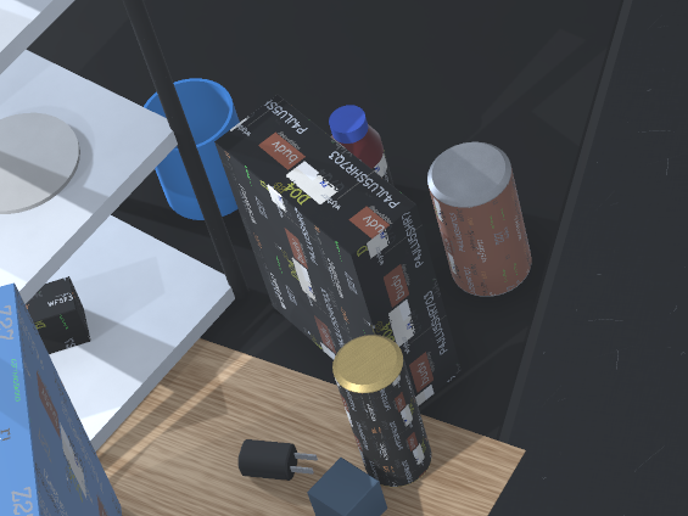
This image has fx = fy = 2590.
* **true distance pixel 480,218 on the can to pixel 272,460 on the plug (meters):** 0.25
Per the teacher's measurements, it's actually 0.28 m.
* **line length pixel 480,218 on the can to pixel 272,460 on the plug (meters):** 0.28
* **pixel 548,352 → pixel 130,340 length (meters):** 1.26
